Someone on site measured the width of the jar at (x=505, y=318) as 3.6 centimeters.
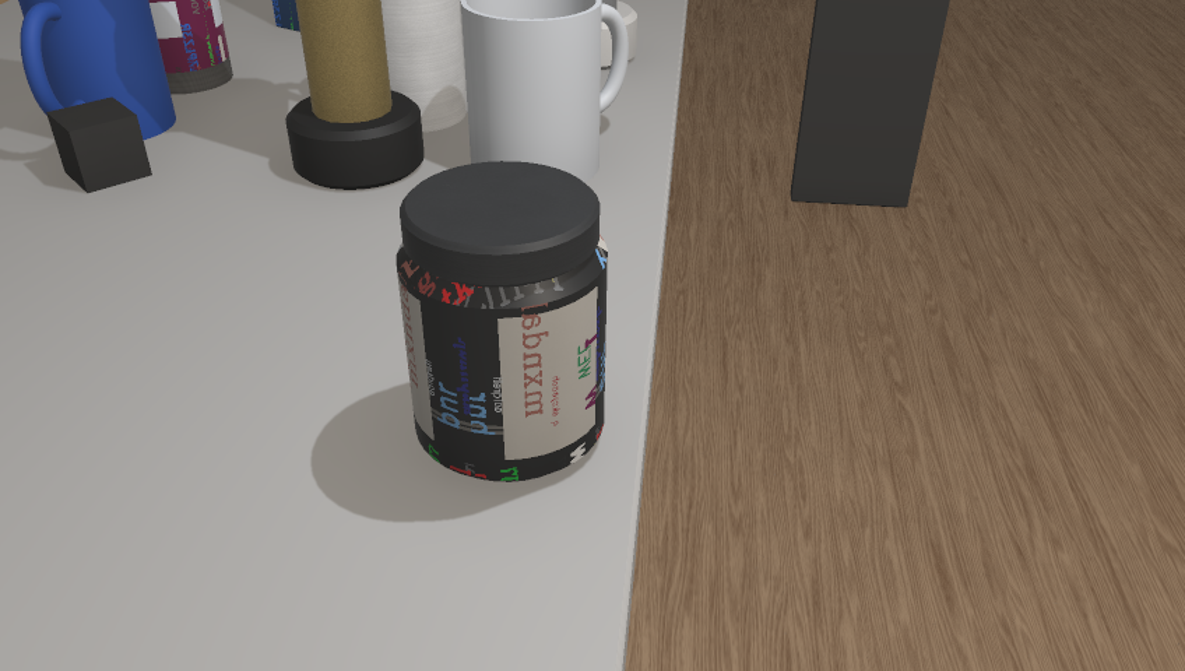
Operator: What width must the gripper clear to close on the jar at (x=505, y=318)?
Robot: 3.6 centimeters
